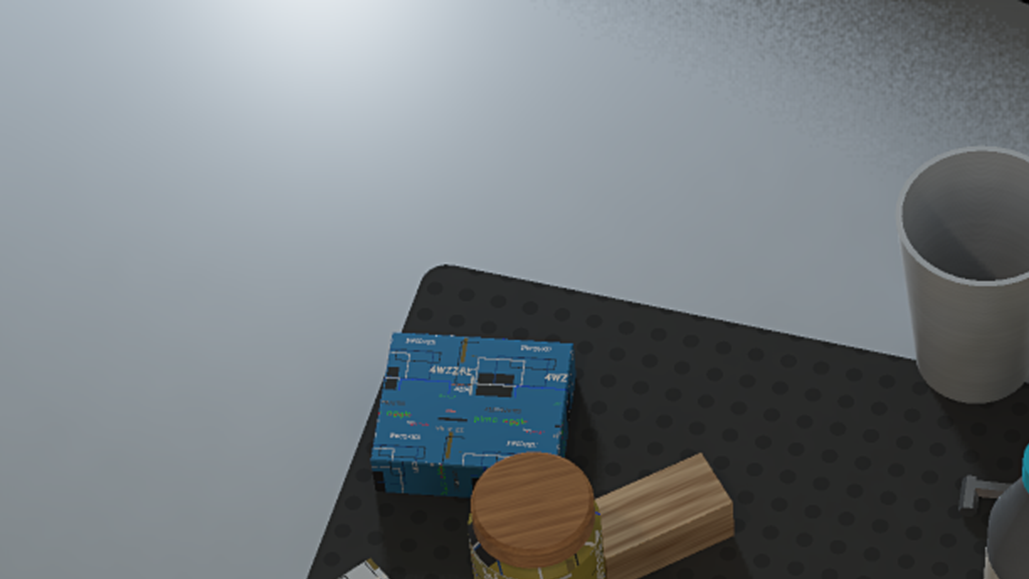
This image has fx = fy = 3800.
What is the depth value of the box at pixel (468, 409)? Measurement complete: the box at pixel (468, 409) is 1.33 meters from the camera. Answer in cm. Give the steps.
Distance = 133.0 cm (given)
There's nothing to calculate: the depth is 133.0 cm.
